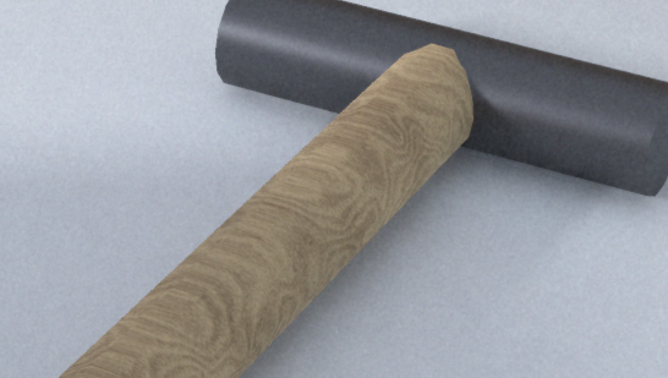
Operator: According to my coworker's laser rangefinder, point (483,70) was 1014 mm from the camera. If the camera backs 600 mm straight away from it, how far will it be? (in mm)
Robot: 1614 mm
